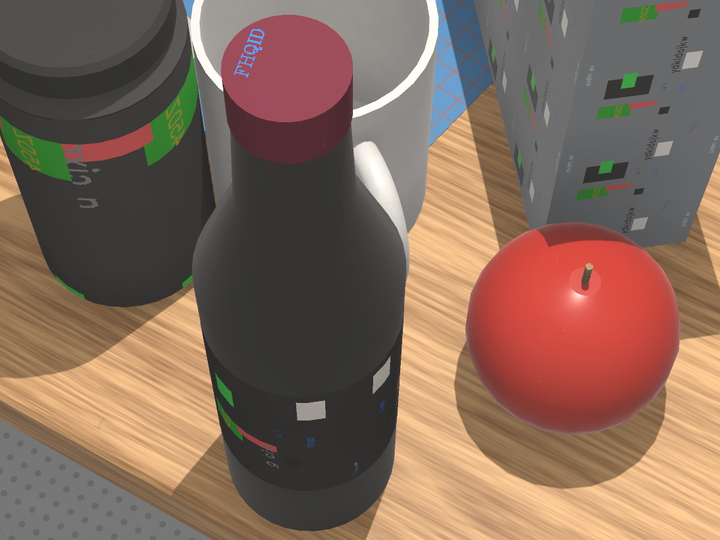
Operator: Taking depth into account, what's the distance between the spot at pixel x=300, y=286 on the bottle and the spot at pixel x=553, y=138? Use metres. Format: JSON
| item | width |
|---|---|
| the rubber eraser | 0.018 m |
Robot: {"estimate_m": 0.163}
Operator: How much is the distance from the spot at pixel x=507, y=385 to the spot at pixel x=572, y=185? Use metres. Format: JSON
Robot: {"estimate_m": 0.077}
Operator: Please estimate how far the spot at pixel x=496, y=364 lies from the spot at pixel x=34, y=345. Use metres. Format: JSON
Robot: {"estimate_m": 0.175}
